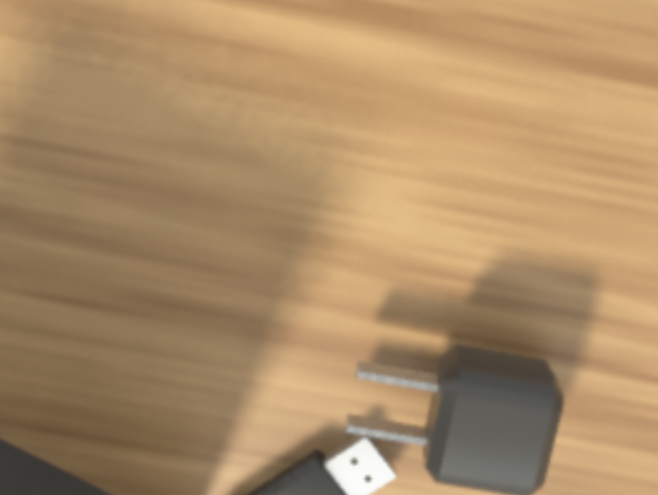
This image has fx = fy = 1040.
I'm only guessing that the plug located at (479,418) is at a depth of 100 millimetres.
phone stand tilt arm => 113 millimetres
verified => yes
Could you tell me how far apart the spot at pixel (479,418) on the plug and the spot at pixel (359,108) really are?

70 millimetres

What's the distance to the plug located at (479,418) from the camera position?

212 millimetres

